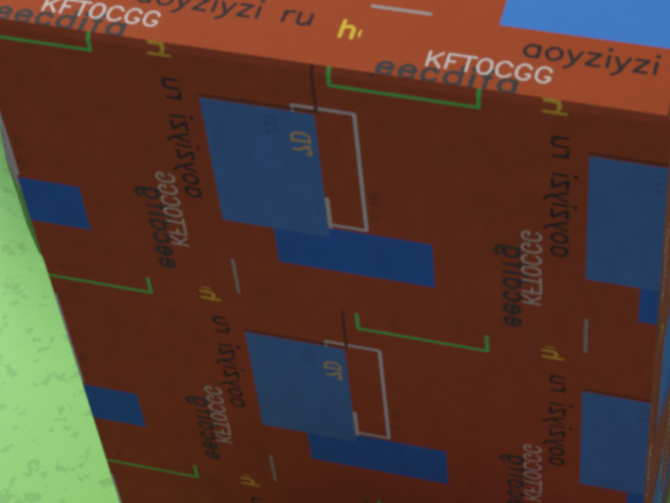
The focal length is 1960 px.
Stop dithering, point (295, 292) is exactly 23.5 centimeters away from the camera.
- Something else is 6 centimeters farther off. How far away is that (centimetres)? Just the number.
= 29.5
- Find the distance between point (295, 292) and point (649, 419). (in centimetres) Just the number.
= 4.5
